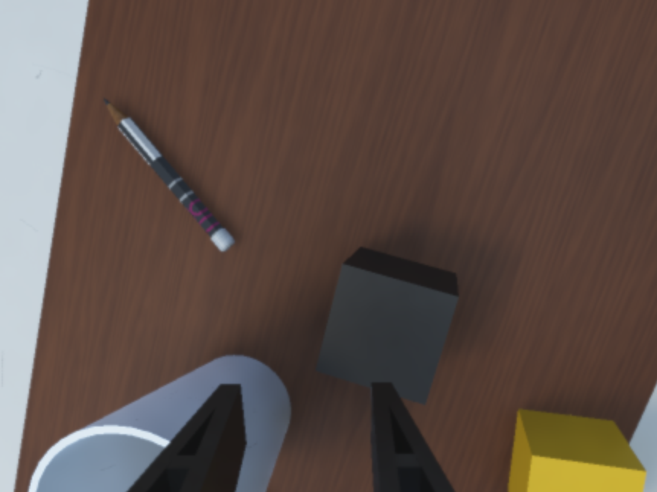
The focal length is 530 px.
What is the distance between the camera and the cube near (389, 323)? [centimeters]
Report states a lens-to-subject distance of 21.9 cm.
21.9 centimeters
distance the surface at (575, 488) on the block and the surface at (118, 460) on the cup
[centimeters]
about 20 centimeters
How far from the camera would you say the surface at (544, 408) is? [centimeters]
about 25.8 centimeters
